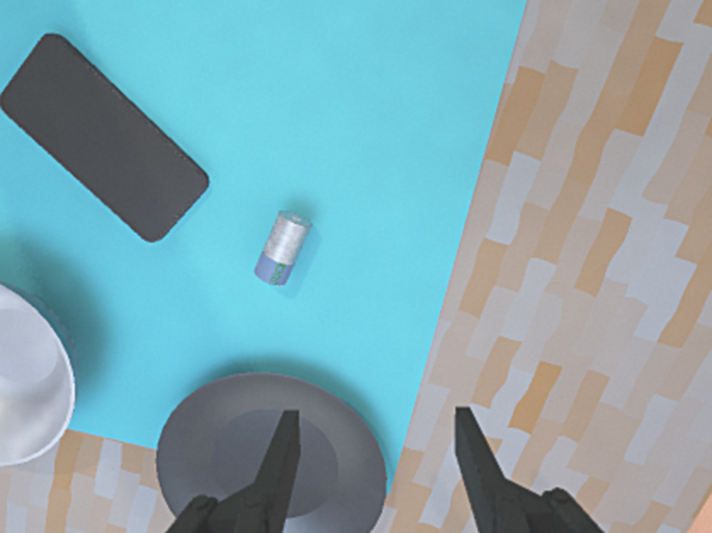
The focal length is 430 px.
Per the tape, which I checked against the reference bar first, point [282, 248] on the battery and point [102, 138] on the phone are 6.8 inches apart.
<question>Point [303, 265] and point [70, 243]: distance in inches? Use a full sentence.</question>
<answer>The vector from point [303, 265] to point [70, 243] has a length of 8.2 inches.</answer>
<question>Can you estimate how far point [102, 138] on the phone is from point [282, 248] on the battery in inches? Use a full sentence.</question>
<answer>The Euclidean distance from point [282, 248] on the battery to point [102, 138] on the phone measures 6.8 inches.</answer>
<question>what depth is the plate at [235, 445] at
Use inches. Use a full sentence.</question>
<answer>The z-distance from the camera to the plate at [235, 445] is 17.1 inches.</answer>
